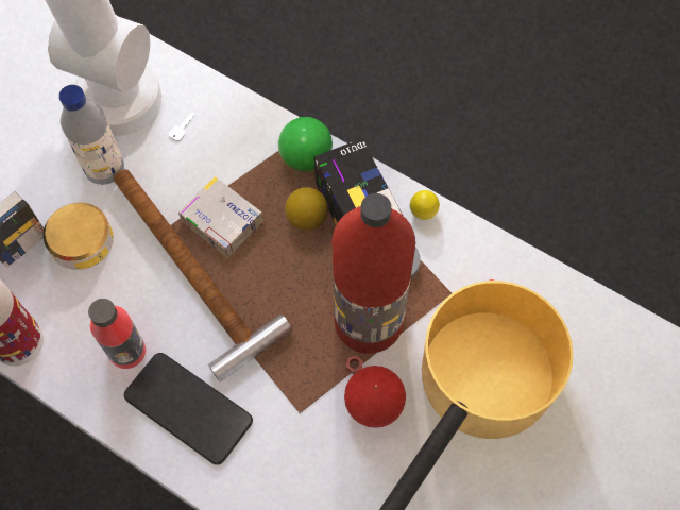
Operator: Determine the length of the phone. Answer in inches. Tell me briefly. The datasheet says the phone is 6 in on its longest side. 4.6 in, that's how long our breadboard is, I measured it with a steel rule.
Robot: You said it's 6 in.
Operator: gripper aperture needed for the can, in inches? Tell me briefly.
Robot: 3.3 in wide.
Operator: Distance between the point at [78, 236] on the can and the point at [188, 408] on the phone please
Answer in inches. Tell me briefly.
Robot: It comes to 10.7 in.
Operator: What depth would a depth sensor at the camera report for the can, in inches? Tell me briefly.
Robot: The depth is 47.9 in.
